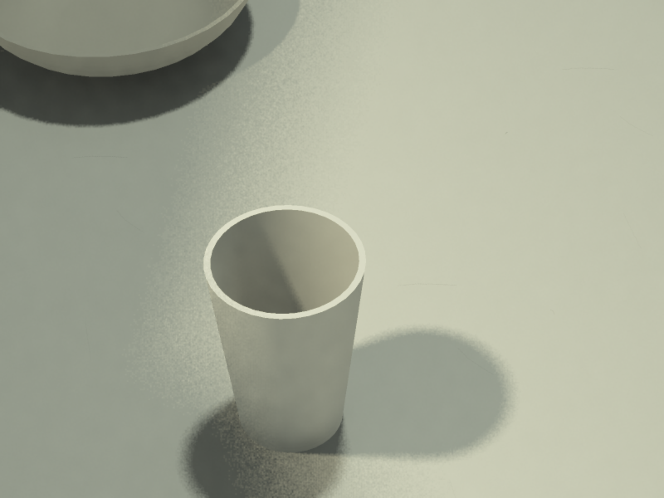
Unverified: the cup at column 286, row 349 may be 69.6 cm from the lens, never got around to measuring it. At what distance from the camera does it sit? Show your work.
True size ≈ 6.4 cm
Endpoints: (221, 344), (358, 311)
Apparent size = √((358 - 221)² + (344 - 311)²) = 141 px
Focal length ≈ 1660 px
Depth = focal length × true size / apparent size = 1660 × 6.4 / 141 = 75.3 cm
